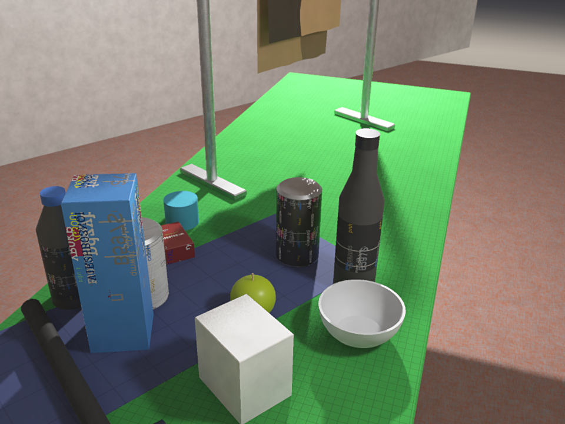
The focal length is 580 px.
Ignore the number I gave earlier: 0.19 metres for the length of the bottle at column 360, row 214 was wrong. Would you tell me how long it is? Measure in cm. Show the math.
Distance from the camera ≈ 76.0 cm
Opposite edges: (355, 279), (367, 129)
Span in the image = sqrt((367 - 355)^2 + (279 - 129)^2) = 150 px
Actual span = distance from the camera * span in the image / focal length = 76.0 * 150 / 580 = 19.7 cm
